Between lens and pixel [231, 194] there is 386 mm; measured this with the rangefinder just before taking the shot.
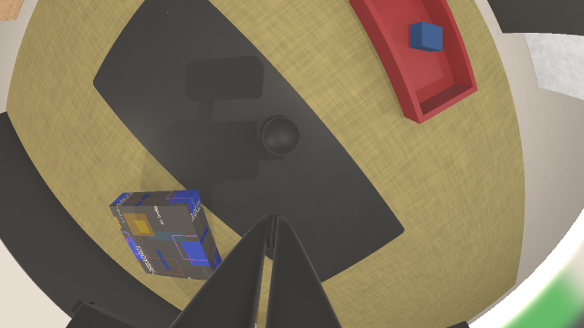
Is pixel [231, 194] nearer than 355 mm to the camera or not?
nope
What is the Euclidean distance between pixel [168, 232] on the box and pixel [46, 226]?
468 mm
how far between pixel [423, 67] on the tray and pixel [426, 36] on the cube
62 mm
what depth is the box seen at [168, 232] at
355 mm
